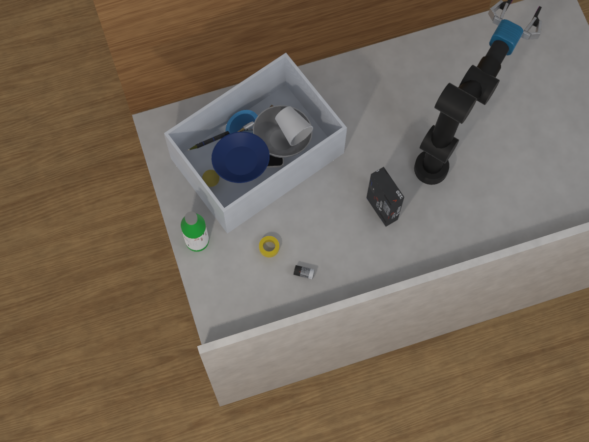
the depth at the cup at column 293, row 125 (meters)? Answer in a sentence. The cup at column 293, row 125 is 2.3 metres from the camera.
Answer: Seen from the camera, the cup at column 293, row 125 lies at a depth of 2.3 metres.
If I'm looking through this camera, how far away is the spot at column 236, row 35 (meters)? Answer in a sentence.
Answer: Relative to the camera, the spot at column 236, row 35 sits at a depth of 2.87 metres.
